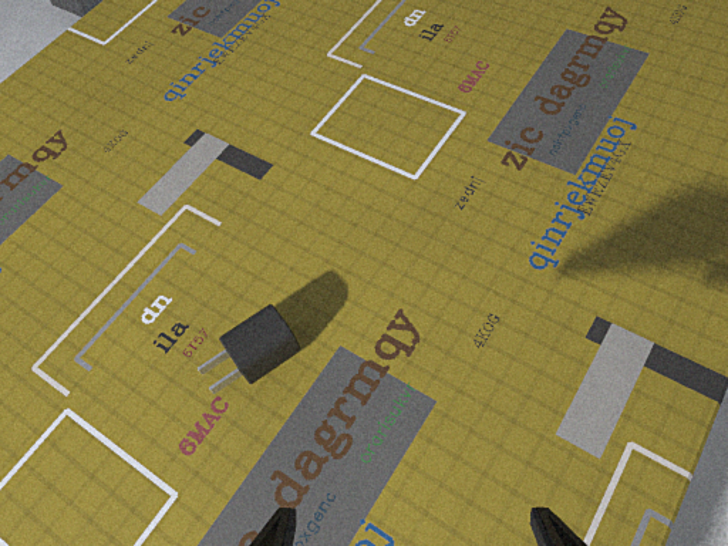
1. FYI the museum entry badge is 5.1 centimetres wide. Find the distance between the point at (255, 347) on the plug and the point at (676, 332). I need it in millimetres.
207
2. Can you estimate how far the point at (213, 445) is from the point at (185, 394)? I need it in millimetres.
32
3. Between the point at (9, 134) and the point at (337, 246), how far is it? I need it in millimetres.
260
